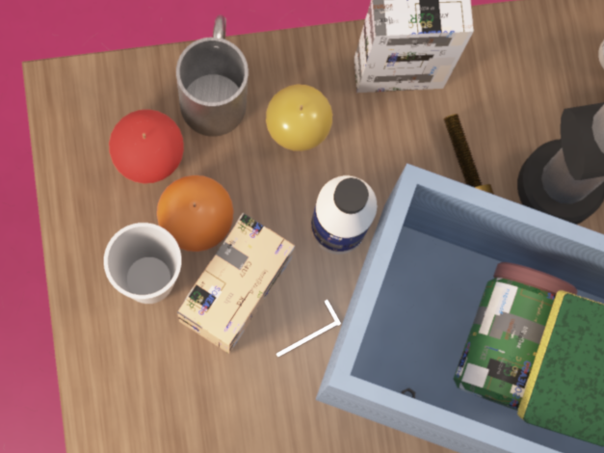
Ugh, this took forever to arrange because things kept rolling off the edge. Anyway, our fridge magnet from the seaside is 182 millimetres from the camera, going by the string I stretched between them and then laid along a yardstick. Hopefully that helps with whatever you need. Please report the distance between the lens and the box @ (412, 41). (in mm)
1209 millimetres

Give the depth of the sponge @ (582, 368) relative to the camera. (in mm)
1147 millimetres

